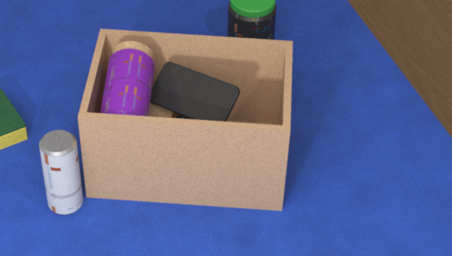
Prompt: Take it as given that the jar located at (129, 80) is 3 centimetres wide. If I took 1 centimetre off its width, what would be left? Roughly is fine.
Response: 2 centimetres

